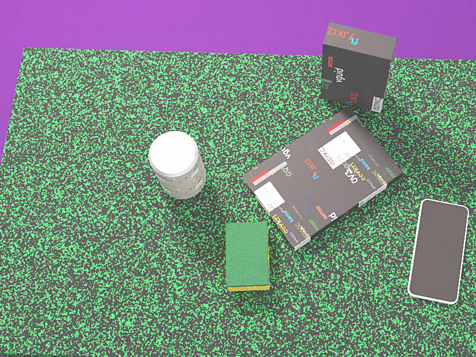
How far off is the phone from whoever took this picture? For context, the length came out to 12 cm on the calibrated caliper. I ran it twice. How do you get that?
Physical span = 12.0 cm (as stated)
Edge pixels: (431, 300), (446, 202)
Apparent span = sqrt((446 - 431)**2 + (300 - 202)**2) = 99 px
Focal length ~ 770 px
Distance from the camera = focal length * physical span / apparent span = 770 * 12.0 / 99 = 93.3 cm
